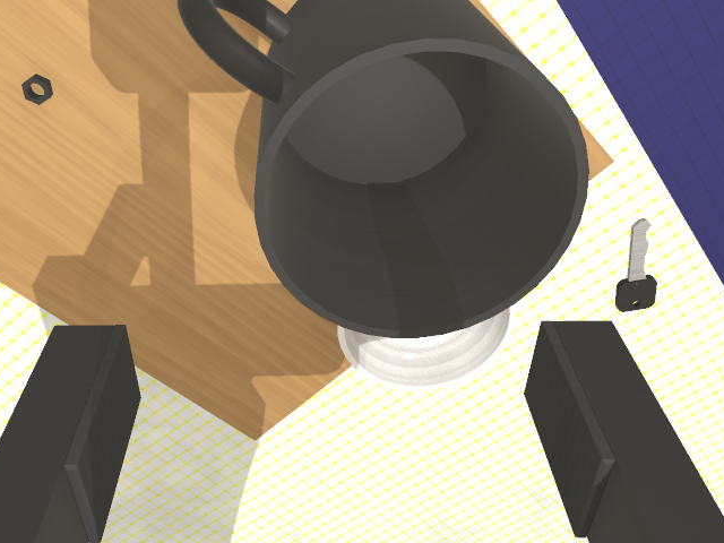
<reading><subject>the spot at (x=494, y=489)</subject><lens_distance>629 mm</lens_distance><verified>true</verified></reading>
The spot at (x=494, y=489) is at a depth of 629 mm.
